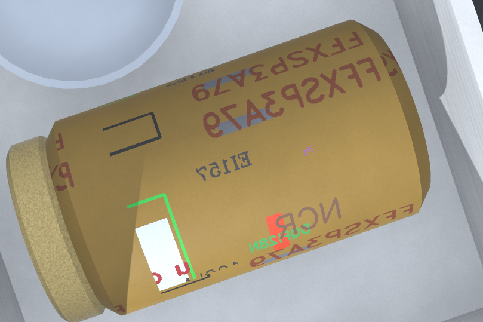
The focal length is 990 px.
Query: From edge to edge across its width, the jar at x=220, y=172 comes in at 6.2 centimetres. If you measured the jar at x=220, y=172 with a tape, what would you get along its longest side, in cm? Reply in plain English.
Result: Along its longest axis, the jar at x=220, y=172 measures 11.8 centimetres.
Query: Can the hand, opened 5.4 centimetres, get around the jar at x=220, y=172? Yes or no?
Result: No.
